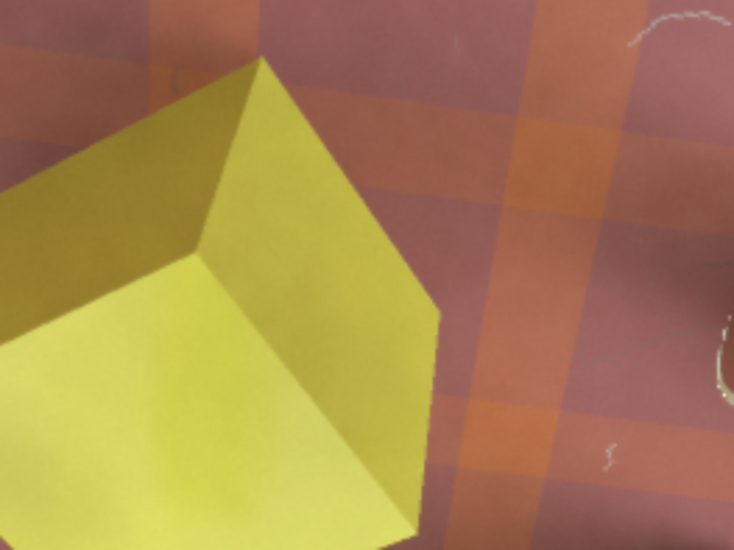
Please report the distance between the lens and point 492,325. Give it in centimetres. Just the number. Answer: 14.9
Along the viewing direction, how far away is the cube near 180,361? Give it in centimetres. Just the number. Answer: 11.6
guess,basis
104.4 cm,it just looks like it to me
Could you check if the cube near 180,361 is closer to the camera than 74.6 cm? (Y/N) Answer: Y.
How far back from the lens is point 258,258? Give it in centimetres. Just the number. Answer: 11.8
